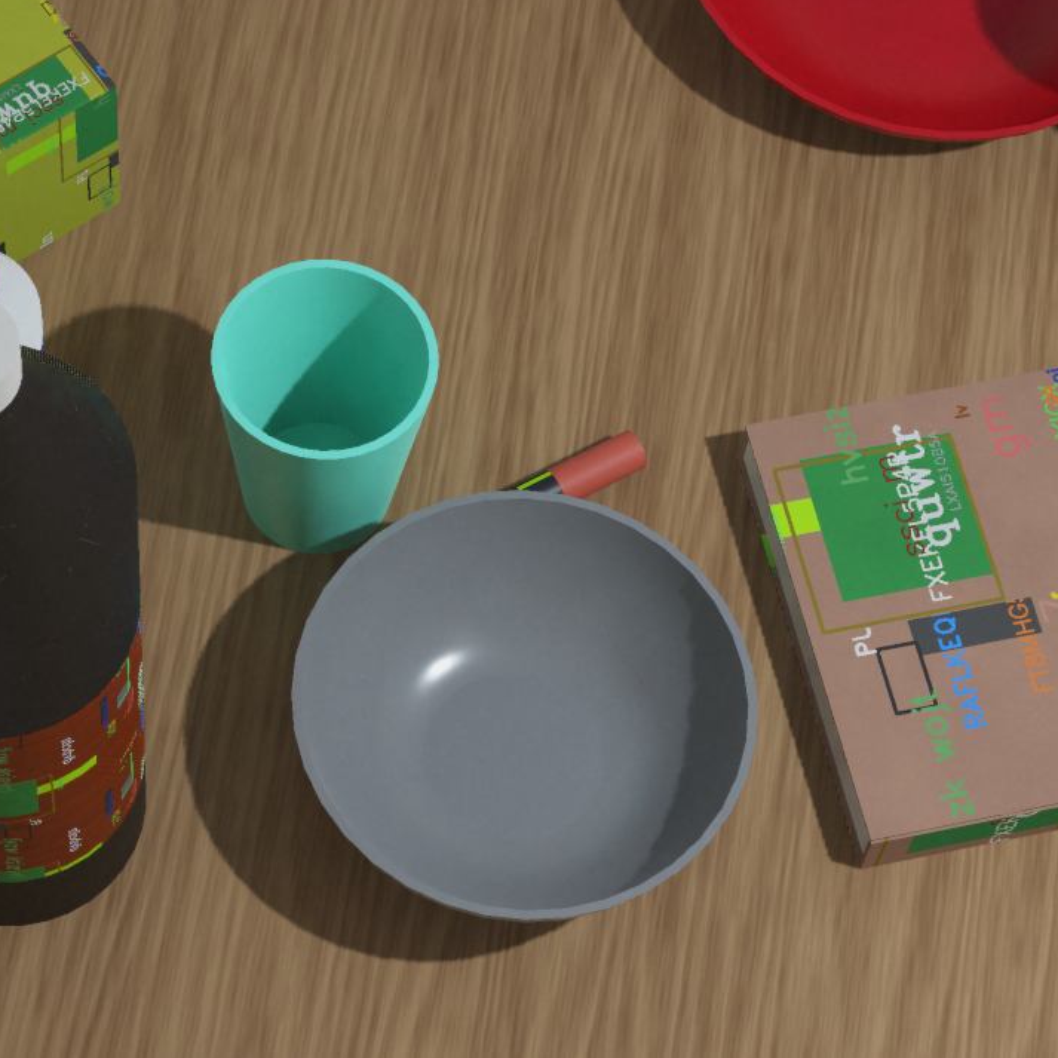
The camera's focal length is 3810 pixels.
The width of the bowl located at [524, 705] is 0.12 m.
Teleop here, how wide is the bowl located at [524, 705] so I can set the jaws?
0.12 m.
